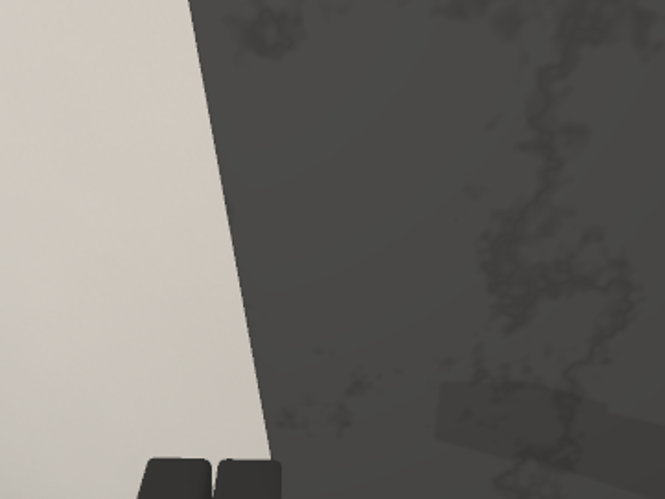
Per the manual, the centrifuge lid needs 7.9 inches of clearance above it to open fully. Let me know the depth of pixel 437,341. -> Along the camera's viewing axis, pixel 437,341 is 5.8 inches out.
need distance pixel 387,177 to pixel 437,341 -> The distance from pixel 387,177 to pixel 437,341 is 1.5 inches.
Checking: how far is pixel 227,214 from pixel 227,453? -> In the real scene, pixel 227,214 and pixel 227,453 are separated by 2.3 inches, point to point.
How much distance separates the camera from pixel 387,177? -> The depth of pixel 387,177 is 5.2 inches.
